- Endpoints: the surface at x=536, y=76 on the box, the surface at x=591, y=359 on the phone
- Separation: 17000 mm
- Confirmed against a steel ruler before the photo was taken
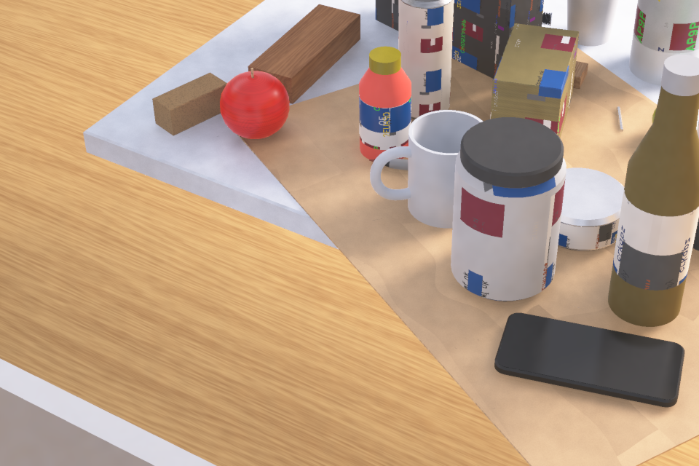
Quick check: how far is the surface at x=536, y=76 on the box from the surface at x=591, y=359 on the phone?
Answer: That 17000 mm doesn't fit this picture. I'd estimate 318 mm.
